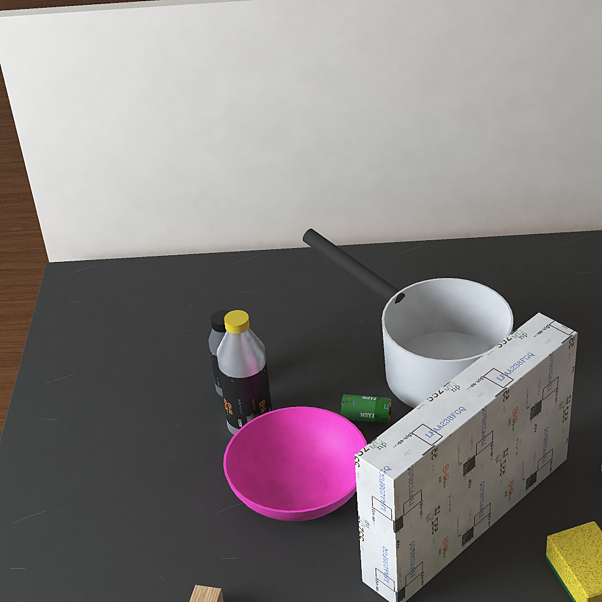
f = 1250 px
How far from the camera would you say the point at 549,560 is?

approximately 1.42m

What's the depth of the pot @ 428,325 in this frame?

approximately 1.73m

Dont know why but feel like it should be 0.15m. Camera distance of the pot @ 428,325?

approximately 1.73m

